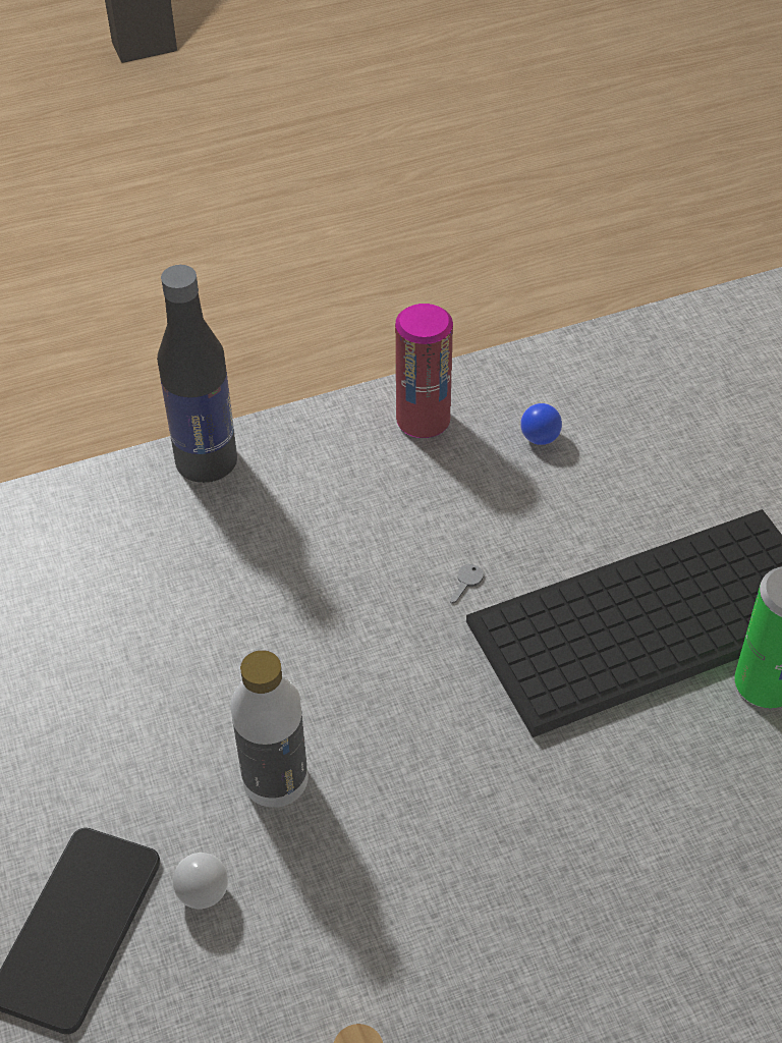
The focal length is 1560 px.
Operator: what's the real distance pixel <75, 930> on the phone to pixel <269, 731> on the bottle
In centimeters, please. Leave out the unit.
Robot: 21.2
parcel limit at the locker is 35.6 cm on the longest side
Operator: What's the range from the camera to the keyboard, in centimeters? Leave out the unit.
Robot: 134.9
